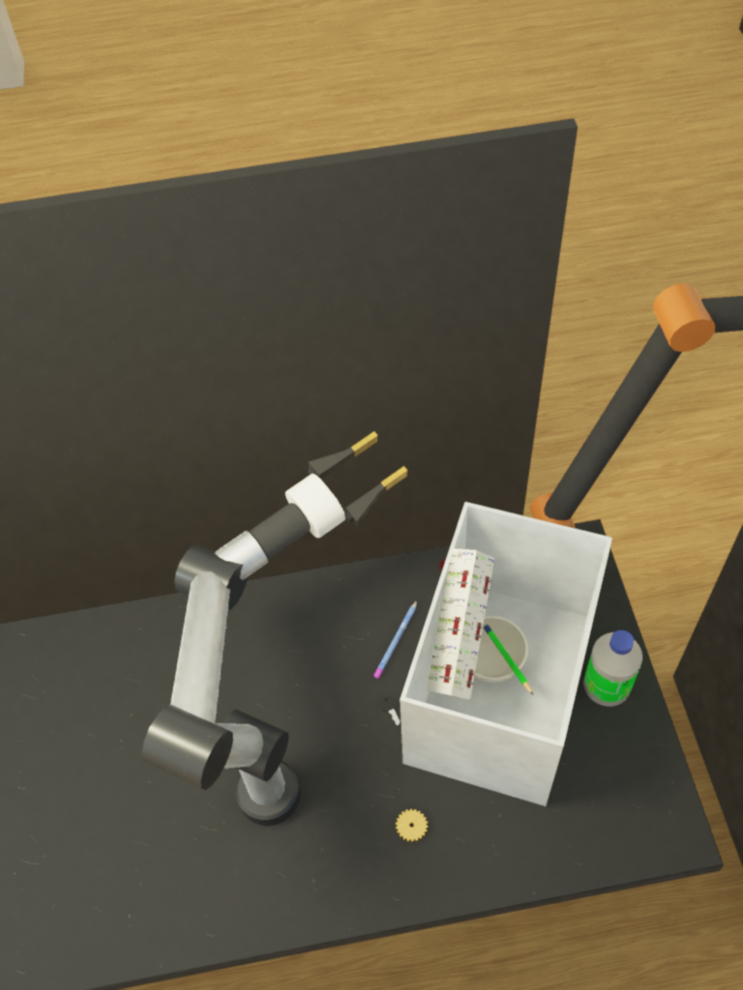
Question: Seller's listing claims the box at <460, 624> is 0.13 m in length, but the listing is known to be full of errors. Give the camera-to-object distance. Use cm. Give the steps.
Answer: Physical size ≈ 18.8 cm
Edges: (448, 695), (474, 550)
Size in the image = √((474 - 448)² + (695 - 550)²) = 147 px
Focal length ≈ 1070 px
Depth = focal length · physical size / size in the image = 1070 · 18.8 / 147 = 136.8 cm
